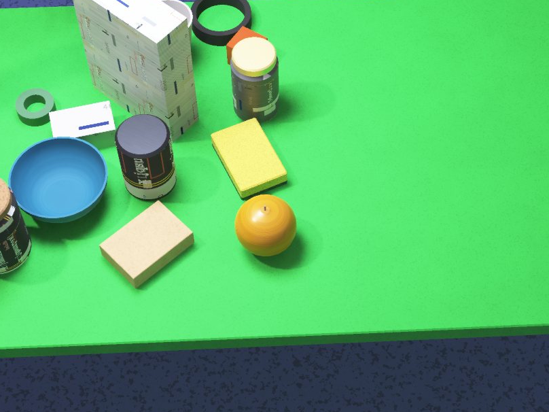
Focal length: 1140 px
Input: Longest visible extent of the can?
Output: 12 centimeters
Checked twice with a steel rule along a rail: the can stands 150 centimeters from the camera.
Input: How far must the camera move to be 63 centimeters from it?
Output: 87 centimeters
